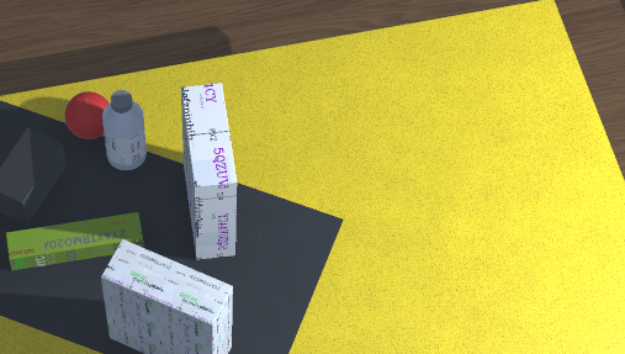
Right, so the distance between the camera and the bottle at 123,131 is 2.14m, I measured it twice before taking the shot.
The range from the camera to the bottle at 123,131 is 2.14m.
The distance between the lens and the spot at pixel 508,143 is 2.28m.
